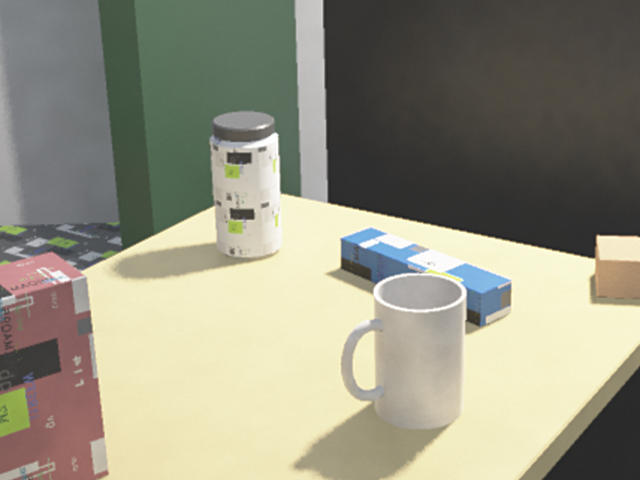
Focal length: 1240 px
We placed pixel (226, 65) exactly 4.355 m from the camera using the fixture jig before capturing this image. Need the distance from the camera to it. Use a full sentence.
In camera coordinates, pixel (226, 65) has a depth of 4.355 m.
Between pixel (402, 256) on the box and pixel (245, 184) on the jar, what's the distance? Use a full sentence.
In the real scene, pixel (402, 256) on the box and pixel (245, 184) on the jar are separated by 0.26 m, point to point.
